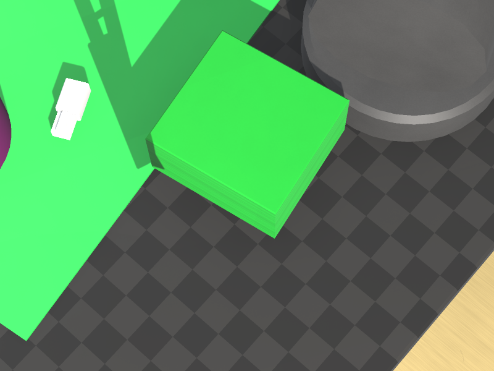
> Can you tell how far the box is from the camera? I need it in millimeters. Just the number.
656
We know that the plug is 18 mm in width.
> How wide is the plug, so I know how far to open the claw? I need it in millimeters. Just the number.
18
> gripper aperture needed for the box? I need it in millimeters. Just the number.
101
